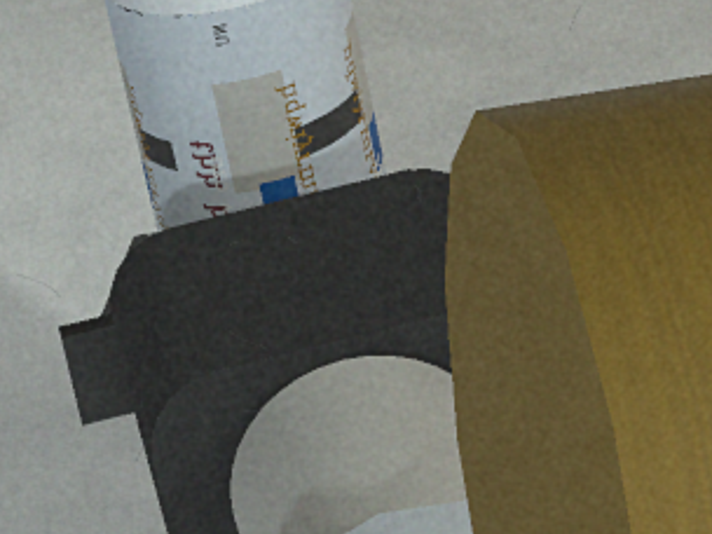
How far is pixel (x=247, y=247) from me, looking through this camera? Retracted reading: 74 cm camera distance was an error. 100.3 cm
